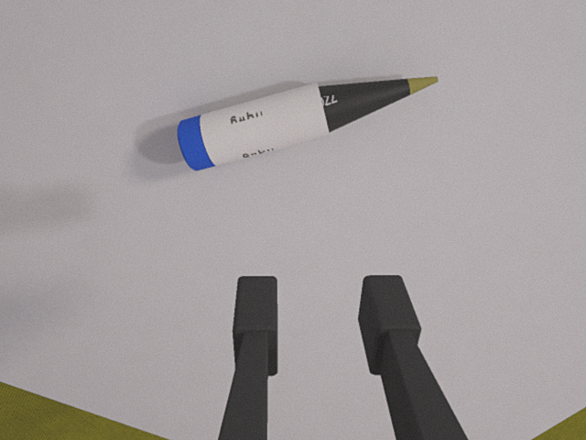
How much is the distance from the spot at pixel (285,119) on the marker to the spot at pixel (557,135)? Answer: 10.4 centimeters
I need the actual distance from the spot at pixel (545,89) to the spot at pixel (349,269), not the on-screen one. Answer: 10.3 centimeters
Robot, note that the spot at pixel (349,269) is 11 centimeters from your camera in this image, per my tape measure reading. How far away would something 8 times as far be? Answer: 88 centimeters
